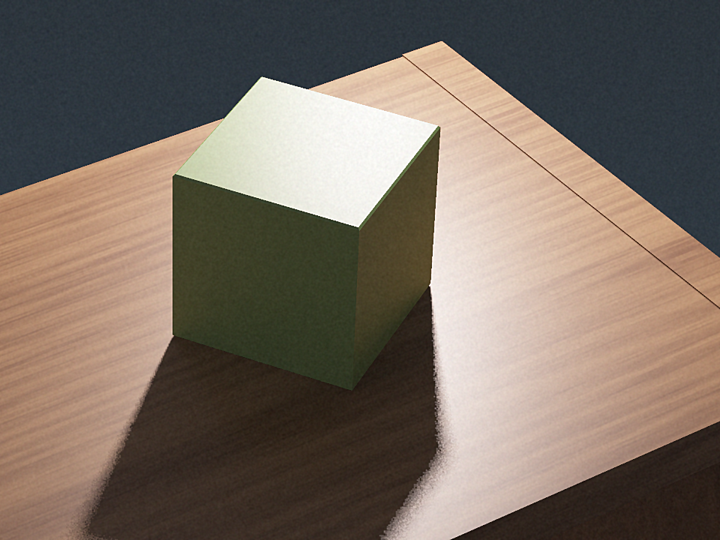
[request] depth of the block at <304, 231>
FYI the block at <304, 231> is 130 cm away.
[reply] 130 cm
